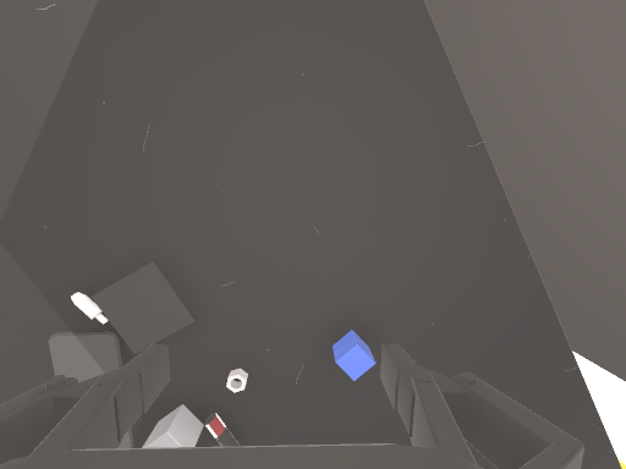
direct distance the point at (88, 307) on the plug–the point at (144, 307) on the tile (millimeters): 52
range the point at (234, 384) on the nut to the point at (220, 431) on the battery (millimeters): 53
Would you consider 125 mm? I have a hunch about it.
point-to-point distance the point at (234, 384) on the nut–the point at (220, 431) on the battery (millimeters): 53
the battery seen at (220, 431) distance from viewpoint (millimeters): 279
